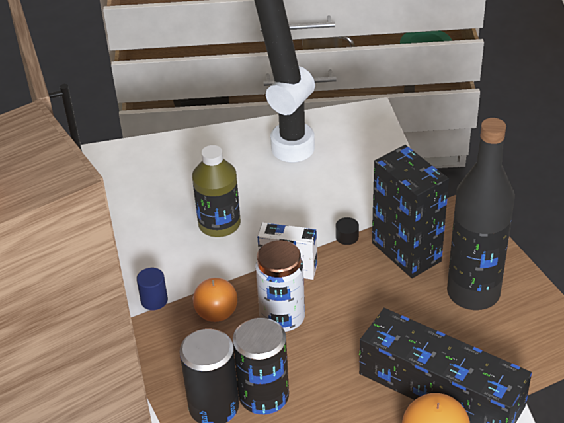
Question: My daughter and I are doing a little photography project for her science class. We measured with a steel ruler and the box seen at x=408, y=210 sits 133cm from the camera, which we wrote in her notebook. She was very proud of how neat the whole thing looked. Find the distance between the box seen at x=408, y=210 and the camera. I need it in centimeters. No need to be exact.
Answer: 133cm

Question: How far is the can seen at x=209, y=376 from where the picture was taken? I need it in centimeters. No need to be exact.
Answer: Roughly 118cm

